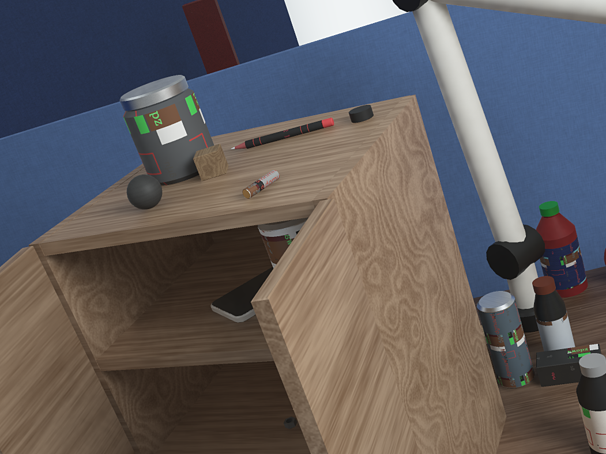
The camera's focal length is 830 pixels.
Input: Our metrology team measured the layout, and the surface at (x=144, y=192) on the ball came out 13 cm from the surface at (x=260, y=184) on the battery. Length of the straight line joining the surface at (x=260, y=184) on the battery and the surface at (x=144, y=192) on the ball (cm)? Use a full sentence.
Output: The 3D distance between the surface at (x=260, y=184) on the battery and the surface at (x=144, y=192) on the ball comes to 13 cm.
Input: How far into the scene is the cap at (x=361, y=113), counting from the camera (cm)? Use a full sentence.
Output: The z-distance from the camera to the cap at (x=361, y=113) is 90.3 cm.
